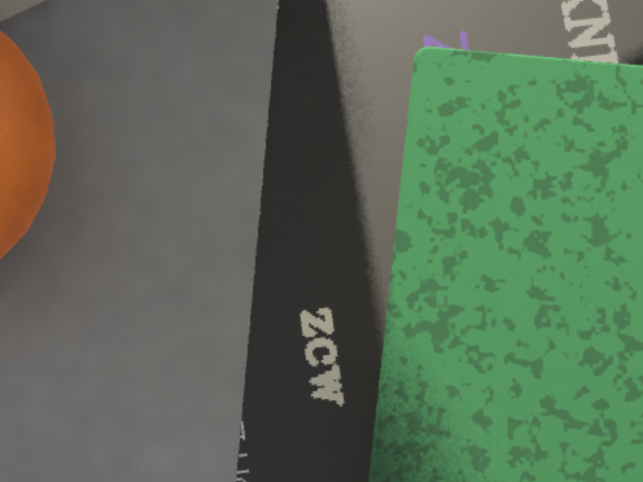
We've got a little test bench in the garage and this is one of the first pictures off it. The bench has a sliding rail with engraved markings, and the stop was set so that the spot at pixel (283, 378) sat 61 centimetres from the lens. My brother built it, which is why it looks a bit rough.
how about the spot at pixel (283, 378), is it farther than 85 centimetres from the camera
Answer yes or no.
no
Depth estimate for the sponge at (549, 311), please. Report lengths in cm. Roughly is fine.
57 centimetres
